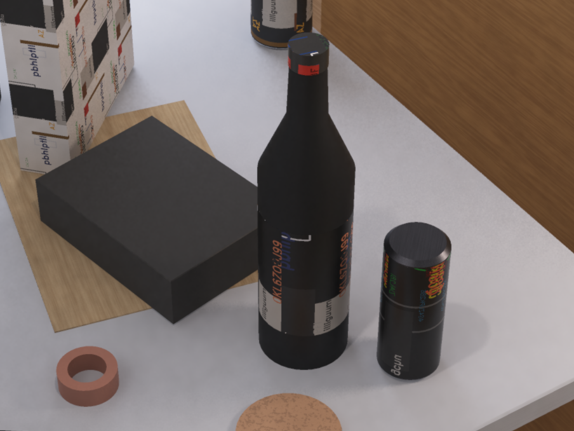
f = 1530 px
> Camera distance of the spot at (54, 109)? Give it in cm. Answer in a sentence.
It's about 141cm away.
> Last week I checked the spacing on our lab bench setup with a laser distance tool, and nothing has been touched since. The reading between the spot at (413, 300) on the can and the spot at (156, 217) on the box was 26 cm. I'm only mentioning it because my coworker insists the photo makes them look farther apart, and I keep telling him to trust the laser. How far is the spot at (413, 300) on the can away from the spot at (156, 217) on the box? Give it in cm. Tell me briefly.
From what you told me, 26cm.
